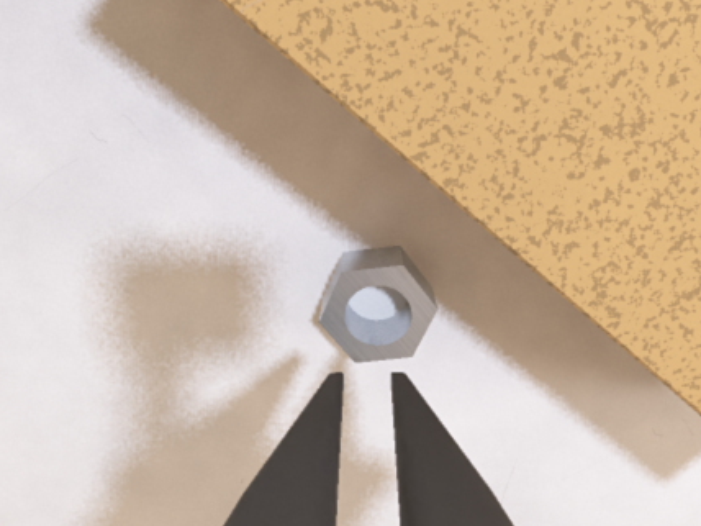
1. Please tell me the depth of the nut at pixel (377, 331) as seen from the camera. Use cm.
about 18.5 cm
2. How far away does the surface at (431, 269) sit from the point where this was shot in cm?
about 18.5 cm
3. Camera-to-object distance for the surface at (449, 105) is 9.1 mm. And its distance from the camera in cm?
Roughly 9.1 cm. The 9.1 mm figure must have the wrong number or unit.
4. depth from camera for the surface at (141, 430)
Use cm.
about 21.3 cm
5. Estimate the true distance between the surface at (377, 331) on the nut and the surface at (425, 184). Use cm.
about 5 cm
